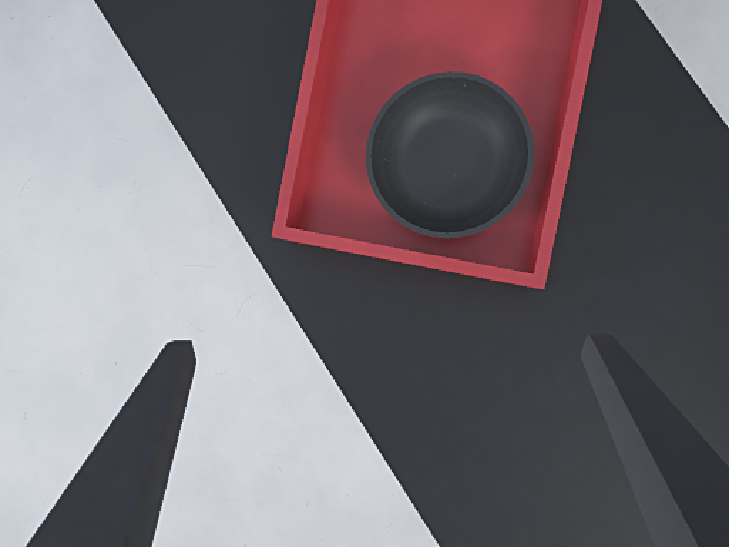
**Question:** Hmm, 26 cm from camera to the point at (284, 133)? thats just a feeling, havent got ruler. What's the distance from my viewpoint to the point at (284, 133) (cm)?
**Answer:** It's 34 cm away.

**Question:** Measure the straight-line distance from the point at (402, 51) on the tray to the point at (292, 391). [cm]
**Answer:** Close to 20.6 cm.

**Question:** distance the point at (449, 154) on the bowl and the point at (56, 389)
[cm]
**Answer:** I get 28 cm.

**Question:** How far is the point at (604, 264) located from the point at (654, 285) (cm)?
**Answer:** Roughly 2.8 cm.

